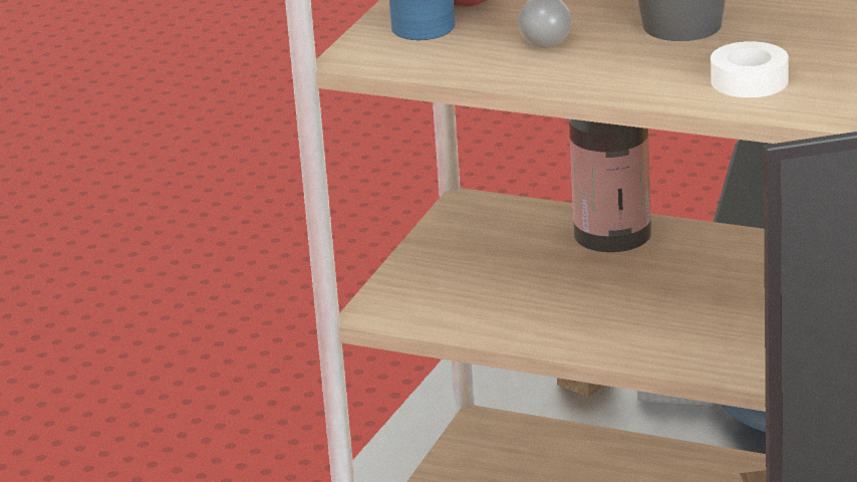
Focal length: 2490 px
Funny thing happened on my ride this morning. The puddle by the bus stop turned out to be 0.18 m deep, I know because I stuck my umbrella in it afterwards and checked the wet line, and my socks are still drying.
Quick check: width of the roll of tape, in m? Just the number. 0.05
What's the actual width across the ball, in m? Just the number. 0.04
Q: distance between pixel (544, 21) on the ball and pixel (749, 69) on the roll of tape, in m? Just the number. 0.17
